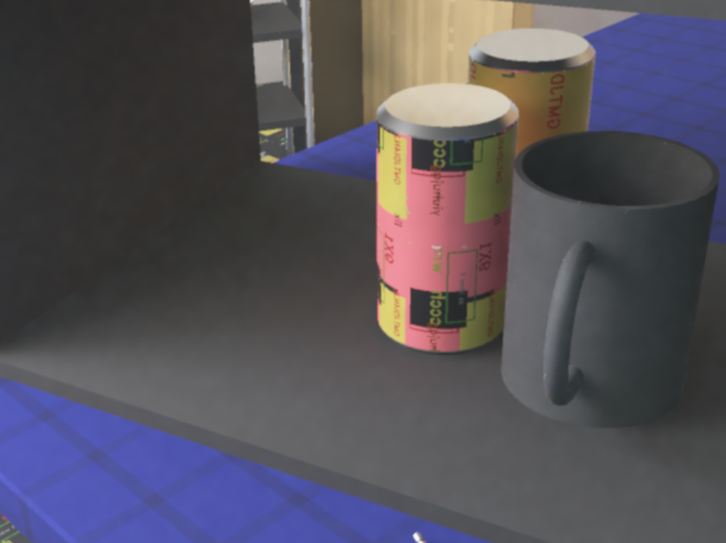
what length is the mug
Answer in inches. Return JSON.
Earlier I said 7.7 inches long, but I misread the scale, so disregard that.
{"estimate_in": 5.4}
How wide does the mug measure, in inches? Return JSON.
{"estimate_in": 3.2}
